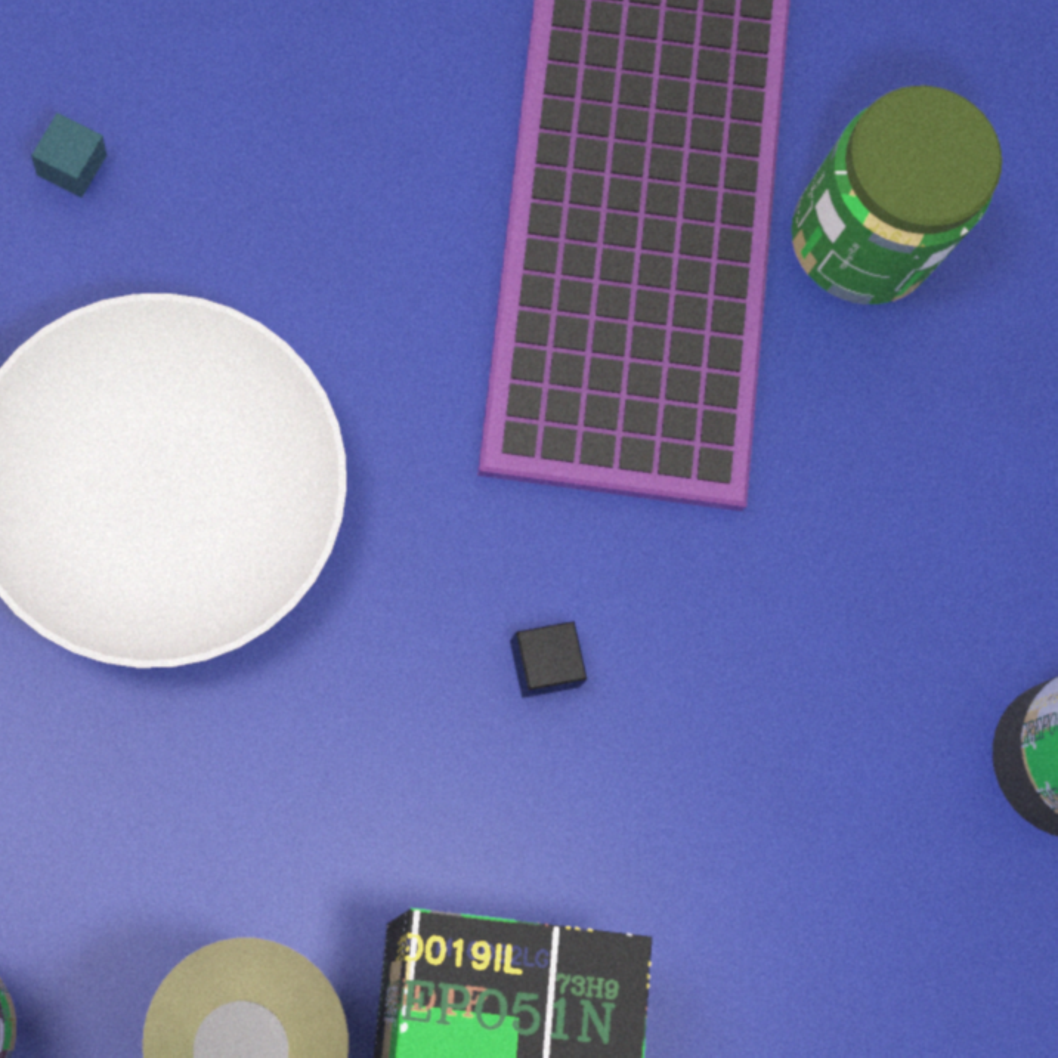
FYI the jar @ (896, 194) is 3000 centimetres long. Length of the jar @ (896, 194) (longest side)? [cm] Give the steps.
3000 centimetres can't be right, so I'll go by the picture.
Distance from the camera ≈ 97.2 cm
Opposite edges: (815, 282), (973, 104)
Size in the image = sqrt((973 - 815)^2 + (282 - 104)^2) = 238 px
Focal length ≈ 2040 px
Real size = distance from the camera * size in the image / focal length = 97.2 * 238 / 2040 = 11.3 cm
